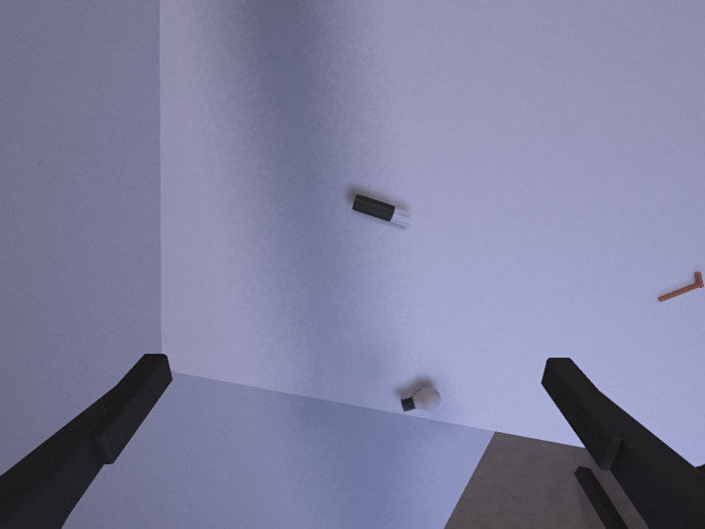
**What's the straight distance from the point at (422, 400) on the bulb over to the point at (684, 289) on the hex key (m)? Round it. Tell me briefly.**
Approximately 0.26 m.

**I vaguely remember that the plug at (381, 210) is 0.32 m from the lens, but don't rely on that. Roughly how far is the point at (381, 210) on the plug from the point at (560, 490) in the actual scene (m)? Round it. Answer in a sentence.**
The distance is about 1.97 m.

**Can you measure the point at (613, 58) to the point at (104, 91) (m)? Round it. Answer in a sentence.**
I get 0.39 m.

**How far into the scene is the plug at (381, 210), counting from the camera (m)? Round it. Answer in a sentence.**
I'd say 0.3 m.

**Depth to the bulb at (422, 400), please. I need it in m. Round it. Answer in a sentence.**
Its depth is about 0.37 m.

